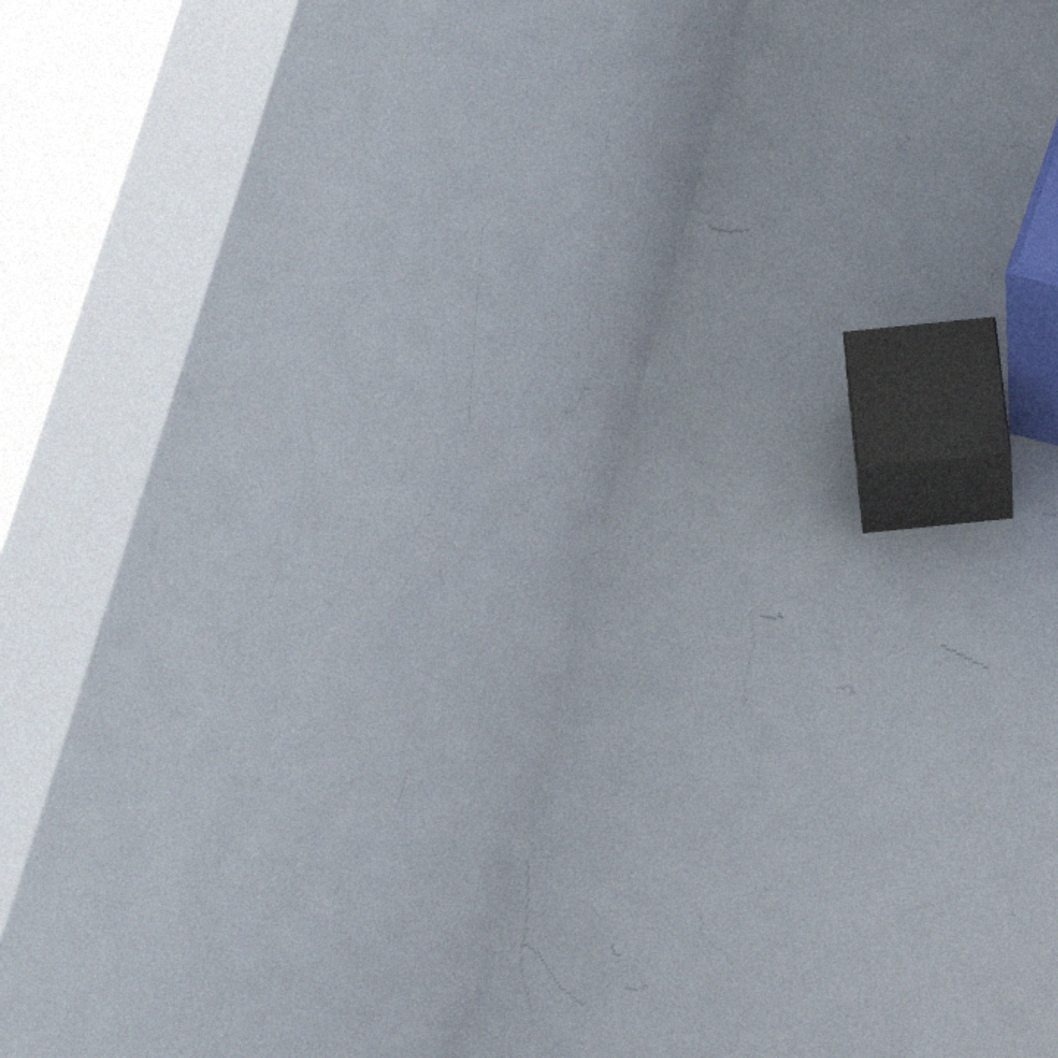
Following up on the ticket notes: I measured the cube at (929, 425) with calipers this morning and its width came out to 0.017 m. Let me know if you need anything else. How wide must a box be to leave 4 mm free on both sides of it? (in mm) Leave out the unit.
25
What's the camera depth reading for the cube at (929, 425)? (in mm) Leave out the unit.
607
